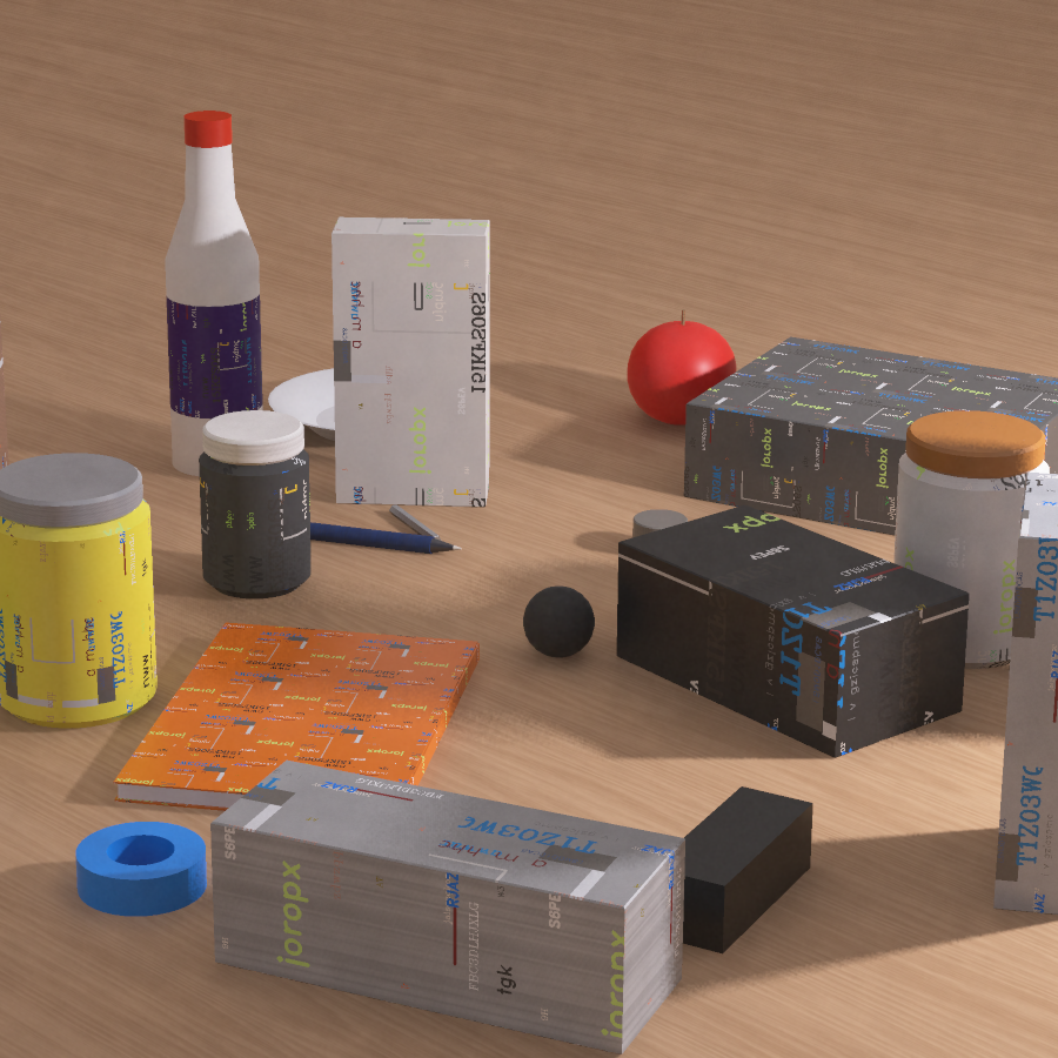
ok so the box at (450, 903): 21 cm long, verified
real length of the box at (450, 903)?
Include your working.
True size = 21.0 cm (given)
So the length is 21.0 cm.
